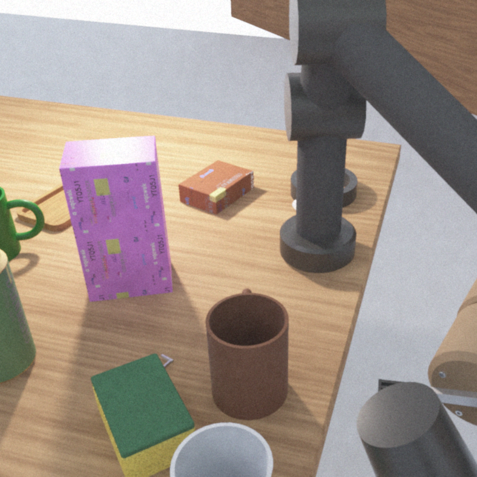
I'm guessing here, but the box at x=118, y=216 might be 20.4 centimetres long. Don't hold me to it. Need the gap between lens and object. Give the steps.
Real size: about 17.7 cm
Opposite edges: (105, 139), (125, 297)
Size in pixels = sqrt((125 - 105)^2 + (297 - 139)^2) = 159 px
Focal length: about 600 px
Distance = focal length * real size / size in pixels = 600 * 17.7 / 159 = 66.8 cm
